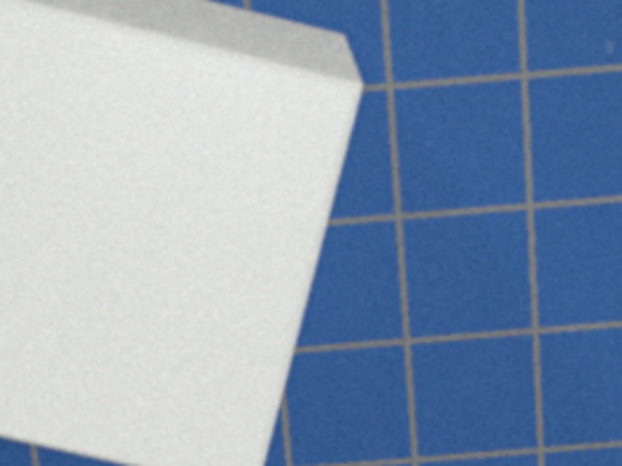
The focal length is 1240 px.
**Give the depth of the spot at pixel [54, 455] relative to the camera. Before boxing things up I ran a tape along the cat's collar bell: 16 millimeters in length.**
Around 207 millimeters.

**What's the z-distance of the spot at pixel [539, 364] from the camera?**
Roughly 204 millimeters.

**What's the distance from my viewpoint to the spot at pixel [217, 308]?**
143 millimeters or so.

